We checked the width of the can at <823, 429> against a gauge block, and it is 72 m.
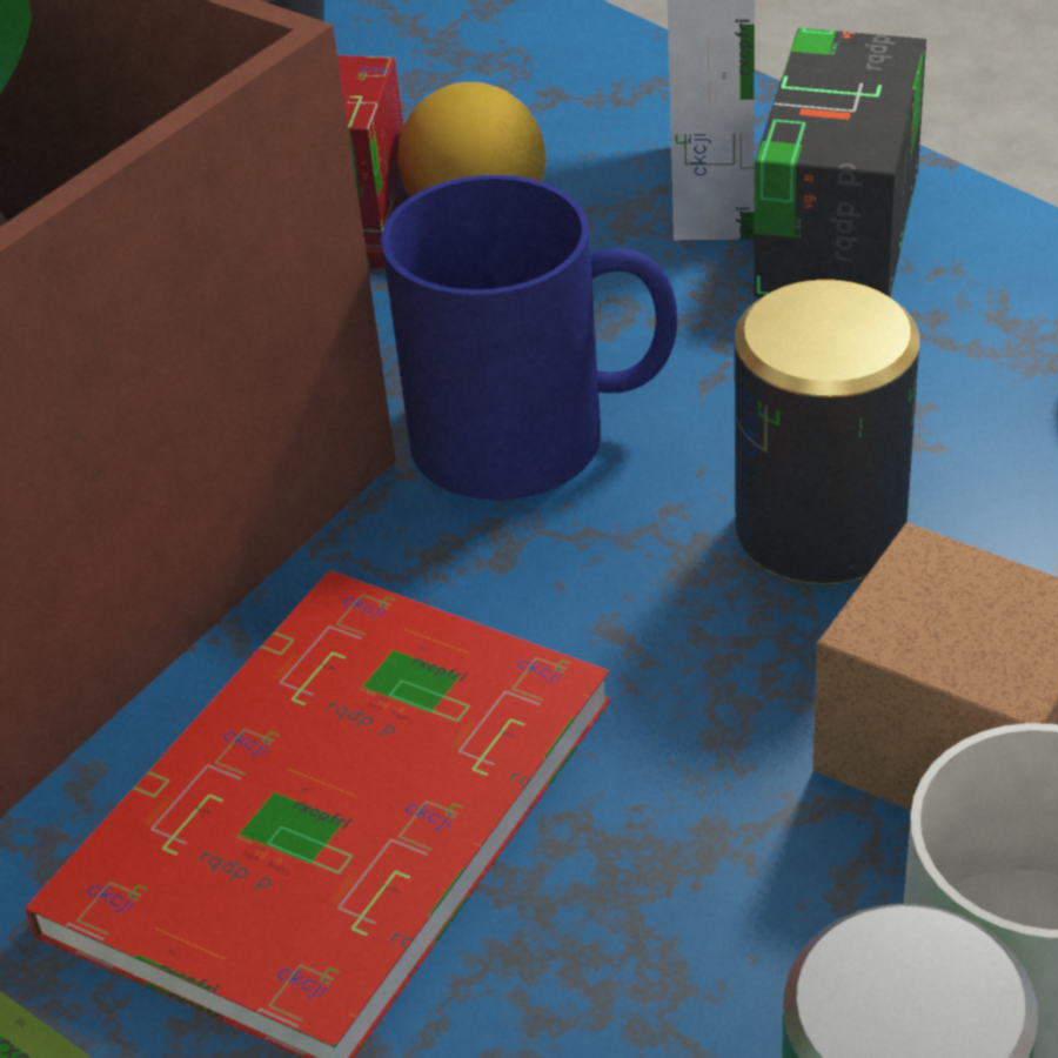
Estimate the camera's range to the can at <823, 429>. 848 millimetres
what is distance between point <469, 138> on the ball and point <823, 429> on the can 300 millimetres
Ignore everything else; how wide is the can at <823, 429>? Roughly 72 millimetres. The 72 m figure must have the wrong number or unit.
